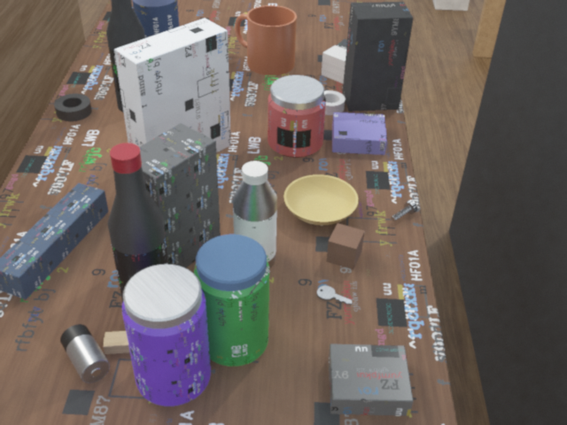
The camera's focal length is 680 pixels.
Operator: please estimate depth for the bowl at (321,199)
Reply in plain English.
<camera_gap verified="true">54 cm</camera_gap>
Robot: 54 cm.
